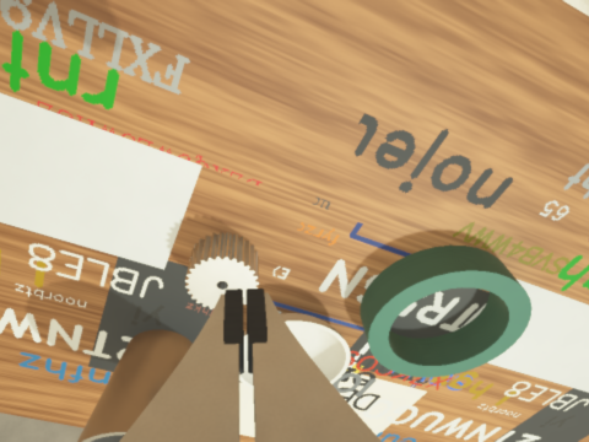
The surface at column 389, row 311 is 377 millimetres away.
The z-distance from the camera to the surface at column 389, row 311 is 377 millimetres.
